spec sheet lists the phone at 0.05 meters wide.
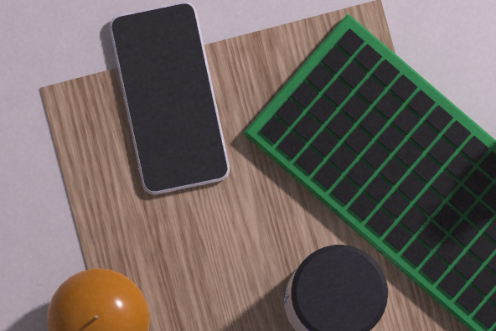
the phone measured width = 0.05 meters.
